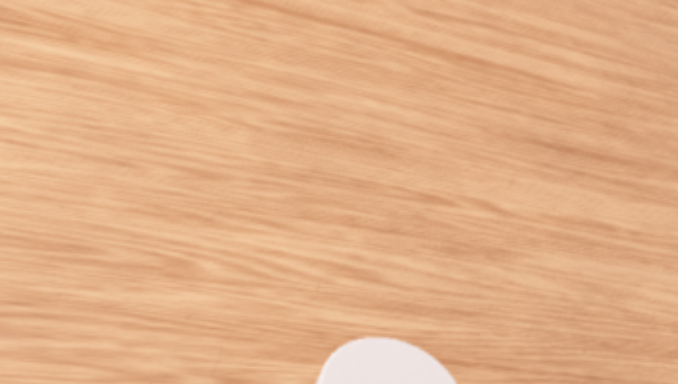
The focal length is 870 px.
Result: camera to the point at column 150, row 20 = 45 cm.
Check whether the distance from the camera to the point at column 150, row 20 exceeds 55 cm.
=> no
